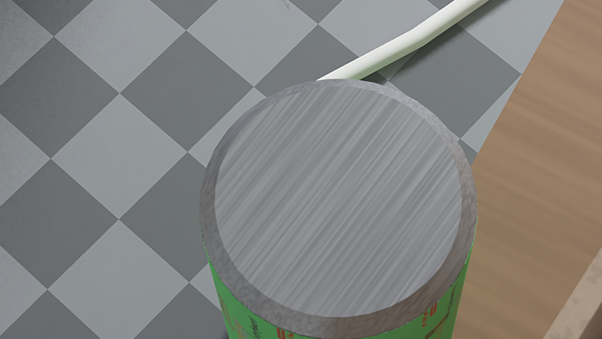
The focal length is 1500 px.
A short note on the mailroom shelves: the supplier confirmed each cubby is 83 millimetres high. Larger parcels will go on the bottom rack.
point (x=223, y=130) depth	492 millimetres.
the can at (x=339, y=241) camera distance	347 millimetres.
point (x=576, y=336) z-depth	236 millimetres.
